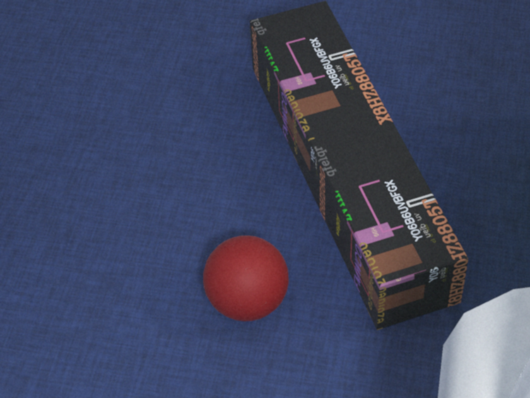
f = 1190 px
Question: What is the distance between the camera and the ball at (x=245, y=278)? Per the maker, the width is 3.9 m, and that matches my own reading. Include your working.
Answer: 3.9 m can't be right, so I'll go by the picture.
Actual size ≈ 3.9 cm
Edges: (203, 278), (288, 278)
Size in pixels = 288 − 203 = 85 px
Depth = focal length × actual size / size in pixels = 1190 × 3.9 / 85 = 54.6 cm
